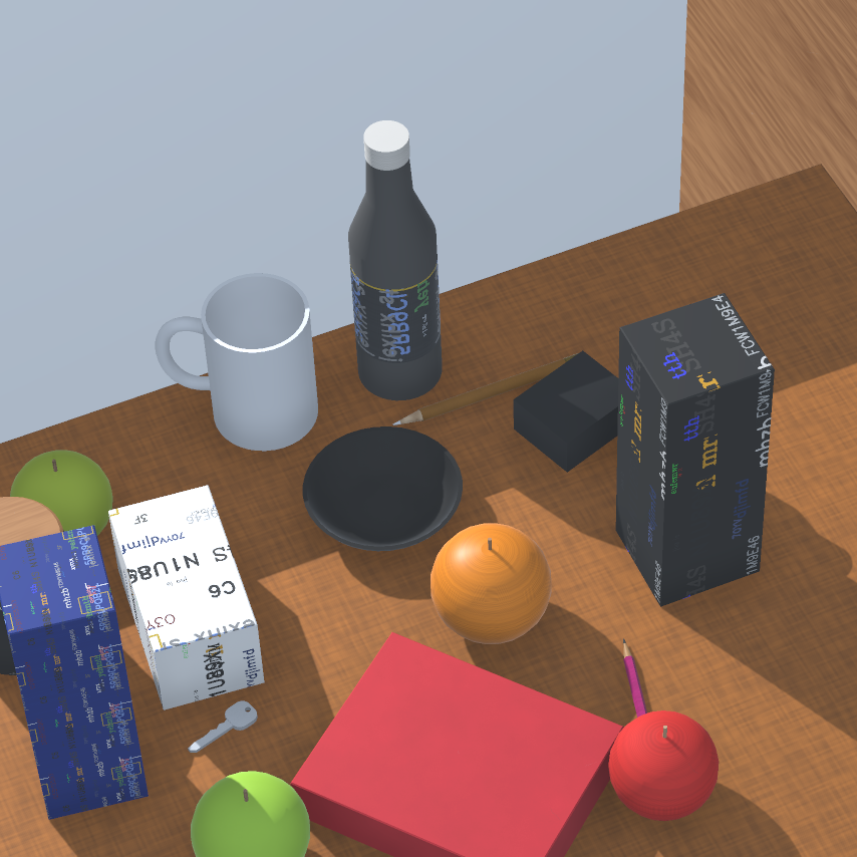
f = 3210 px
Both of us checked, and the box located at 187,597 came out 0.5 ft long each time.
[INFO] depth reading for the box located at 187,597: 7.5 ft.
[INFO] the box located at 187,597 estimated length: 0.5 ft.
